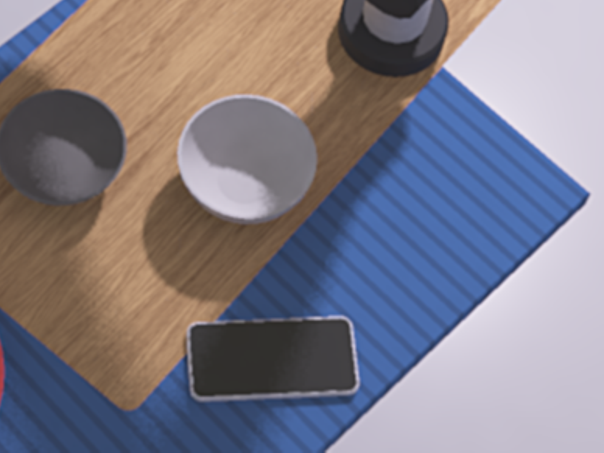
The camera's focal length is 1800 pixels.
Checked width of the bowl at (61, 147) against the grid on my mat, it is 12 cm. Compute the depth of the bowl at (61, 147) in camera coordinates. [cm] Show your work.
True size = 12.0 cm, as given
Edges: (17, 190), (104, 103)
Size in pixels = sqrt((104 - 17)^2 + (190 - 103)^2) = 123 px
Distance from the camera = focal length * true size / size in pixels = 1800 * 12.0 / 123 = 175.6 cm
